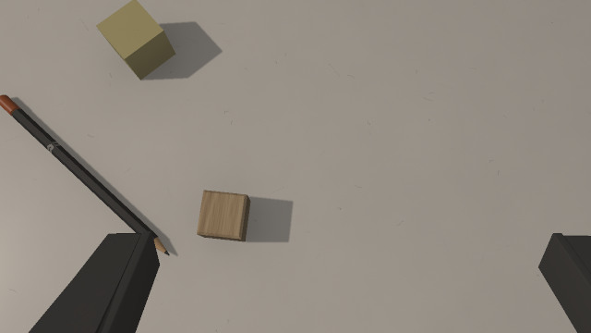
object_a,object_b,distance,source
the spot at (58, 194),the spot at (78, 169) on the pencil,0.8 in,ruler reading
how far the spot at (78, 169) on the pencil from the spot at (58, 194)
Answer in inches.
A straight line from the spot at (78, 169) on the pencil to the spot at (58, 194) would be 0.8 in long.
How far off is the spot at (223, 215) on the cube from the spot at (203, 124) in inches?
Taking depth into account, the spot at (223, 215) on the cube and the spot at (203, 124) are 2.7 in apart.
